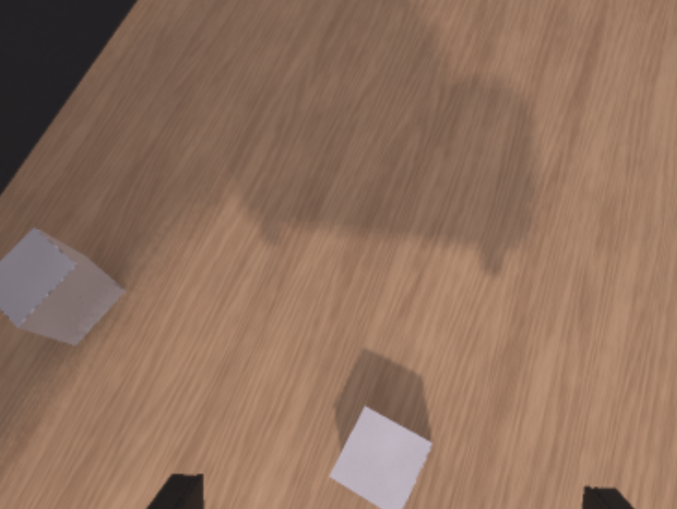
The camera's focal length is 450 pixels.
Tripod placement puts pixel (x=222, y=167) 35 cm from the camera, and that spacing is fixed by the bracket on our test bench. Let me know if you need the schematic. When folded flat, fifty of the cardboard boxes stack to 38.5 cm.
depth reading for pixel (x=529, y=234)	27.9 cm
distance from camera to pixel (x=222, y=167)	35 cm
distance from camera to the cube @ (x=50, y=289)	27.6 cm
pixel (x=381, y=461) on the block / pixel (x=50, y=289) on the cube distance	21.6 cm
